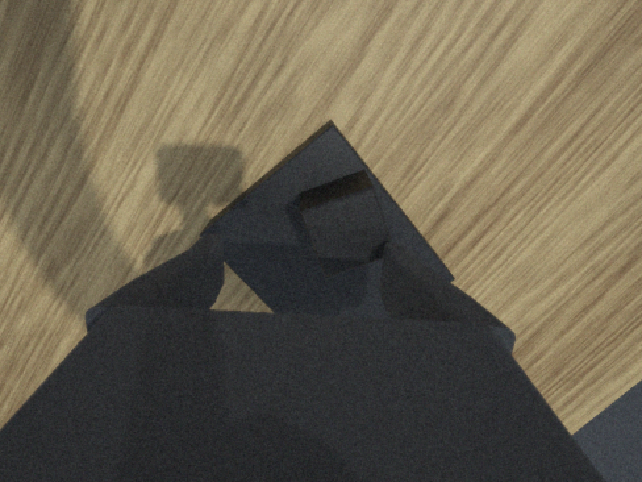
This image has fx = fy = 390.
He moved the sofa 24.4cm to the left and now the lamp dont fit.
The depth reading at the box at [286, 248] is 19.4cm.
